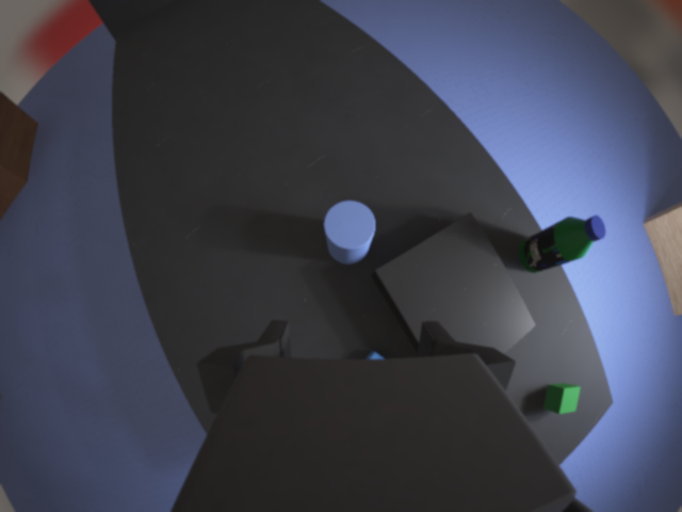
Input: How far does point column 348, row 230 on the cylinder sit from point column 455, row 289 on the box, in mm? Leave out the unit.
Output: 150
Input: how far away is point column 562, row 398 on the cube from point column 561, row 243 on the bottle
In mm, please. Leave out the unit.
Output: 235
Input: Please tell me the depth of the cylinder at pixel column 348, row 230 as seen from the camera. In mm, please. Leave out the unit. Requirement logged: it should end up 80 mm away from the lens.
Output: 301
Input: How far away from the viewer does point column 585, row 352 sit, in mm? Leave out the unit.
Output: 338
